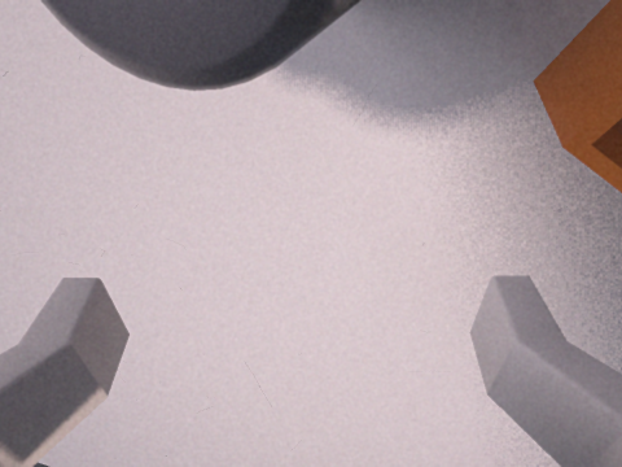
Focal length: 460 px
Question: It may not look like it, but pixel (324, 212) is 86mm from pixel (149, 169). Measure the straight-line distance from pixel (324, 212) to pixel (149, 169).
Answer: 86mm

